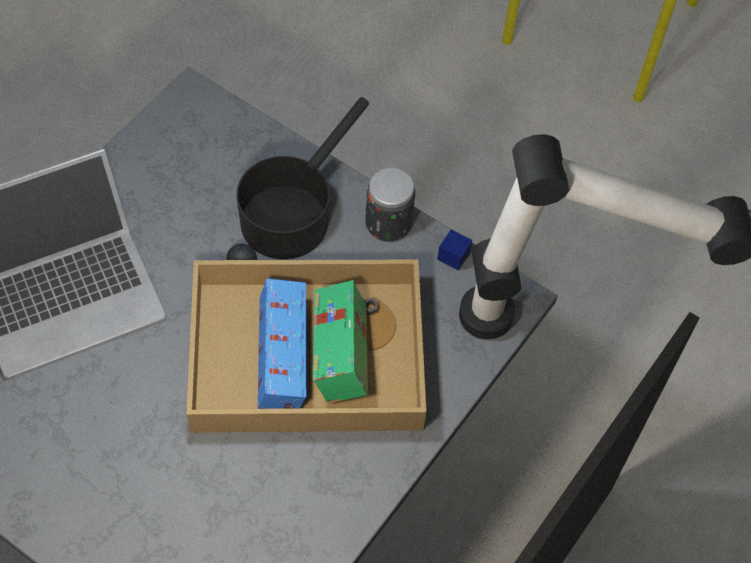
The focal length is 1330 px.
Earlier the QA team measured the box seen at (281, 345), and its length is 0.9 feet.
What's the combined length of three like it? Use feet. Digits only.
2.7

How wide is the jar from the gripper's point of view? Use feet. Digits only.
0.3

